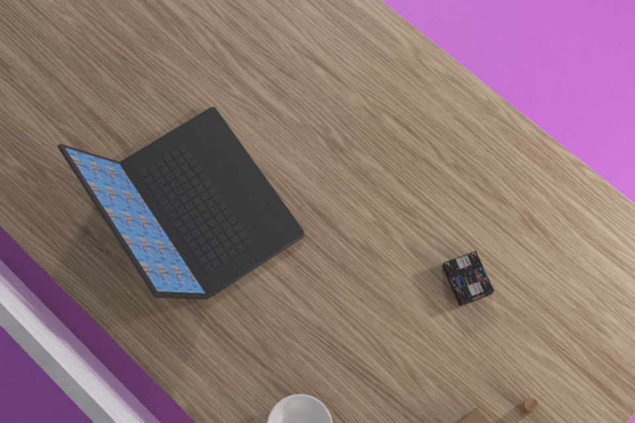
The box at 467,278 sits 1.8m from the camera.
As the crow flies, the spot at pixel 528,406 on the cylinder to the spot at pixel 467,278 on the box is 0.3m.
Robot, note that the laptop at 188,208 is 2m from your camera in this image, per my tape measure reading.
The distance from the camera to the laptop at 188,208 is 2m.
